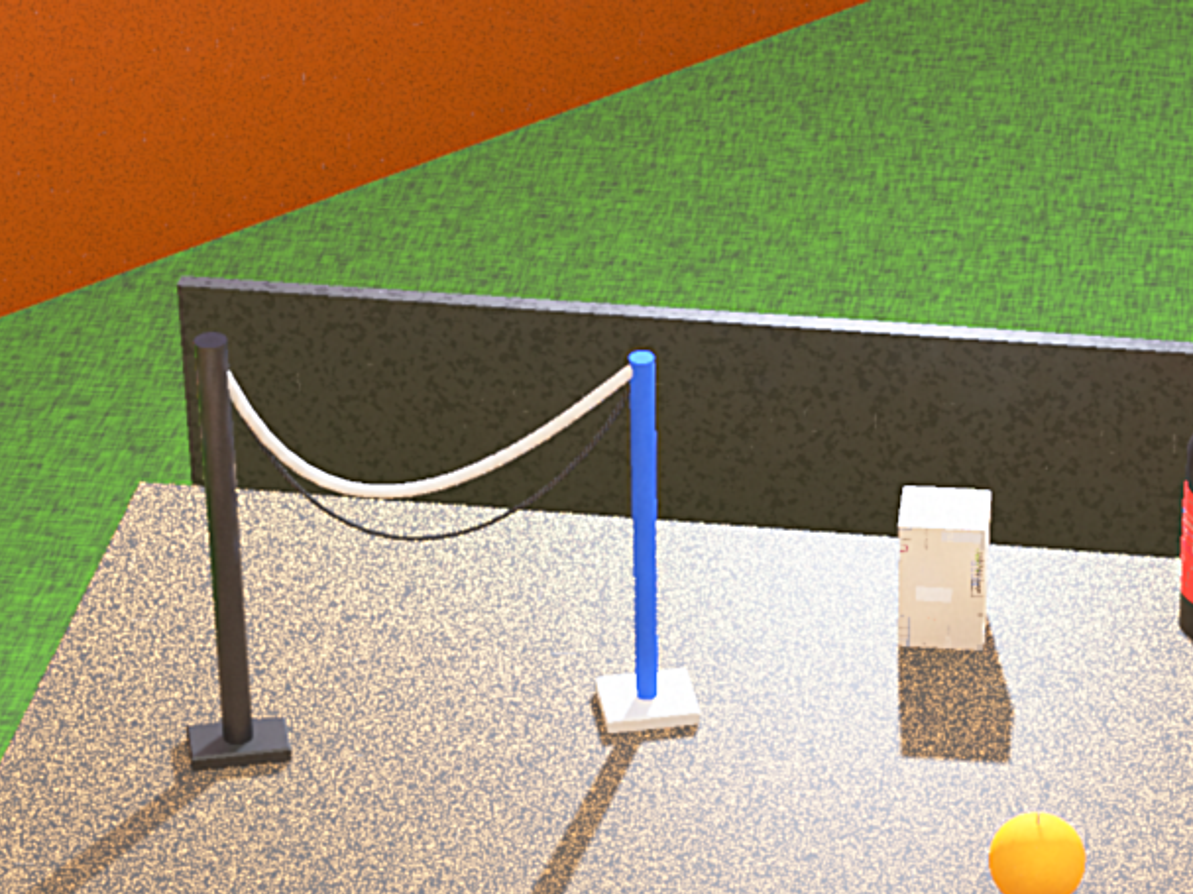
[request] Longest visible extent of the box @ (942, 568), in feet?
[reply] ~0.5 feet
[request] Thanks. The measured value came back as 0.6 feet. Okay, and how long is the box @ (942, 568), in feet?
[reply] 0.6 feet
